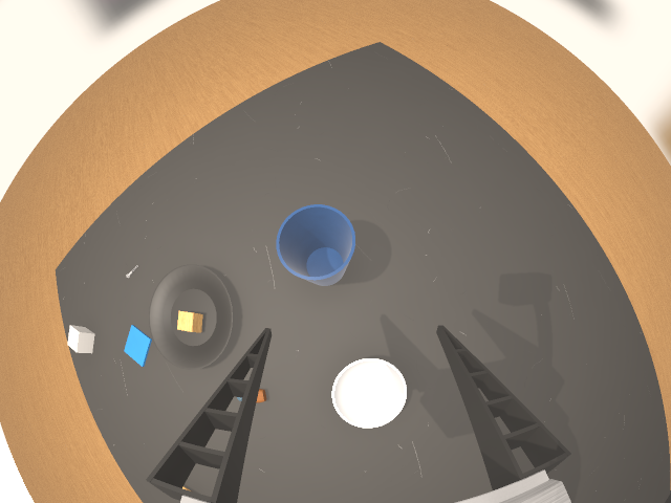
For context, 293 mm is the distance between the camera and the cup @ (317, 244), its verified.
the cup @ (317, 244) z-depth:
293 mm.
